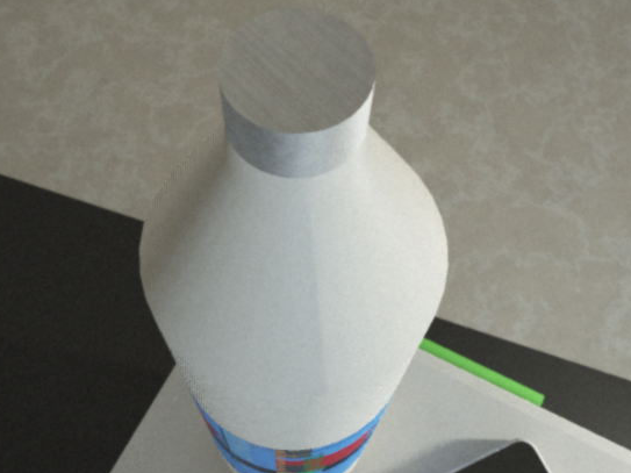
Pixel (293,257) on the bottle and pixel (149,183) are 153.6 cm apart.
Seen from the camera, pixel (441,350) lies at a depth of 52.3 cm.
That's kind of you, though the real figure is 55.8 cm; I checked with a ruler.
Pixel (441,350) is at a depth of 55.8 cm.
